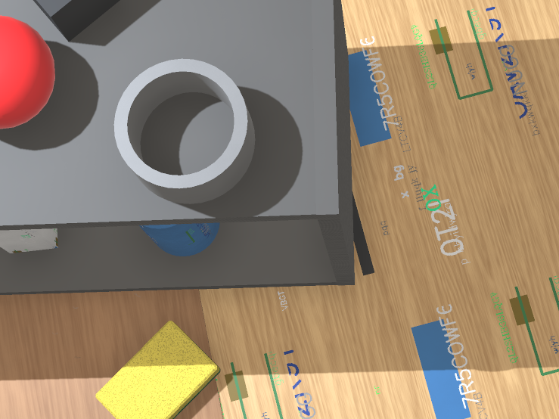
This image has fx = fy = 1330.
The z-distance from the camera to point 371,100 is 130 cm.
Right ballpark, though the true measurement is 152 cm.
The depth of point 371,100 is 152 cm.
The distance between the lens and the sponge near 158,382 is 144 cm.
